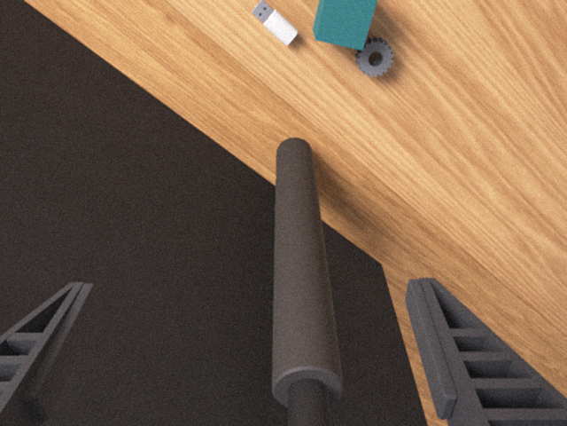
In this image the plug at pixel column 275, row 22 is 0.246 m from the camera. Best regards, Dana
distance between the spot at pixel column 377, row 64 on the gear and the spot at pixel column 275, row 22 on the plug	0.063 m
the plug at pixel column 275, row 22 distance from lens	0.246 m
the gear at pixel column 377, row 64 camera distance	0.257 m
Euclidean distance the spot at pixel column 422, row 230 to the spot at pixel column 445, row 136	0.66 m
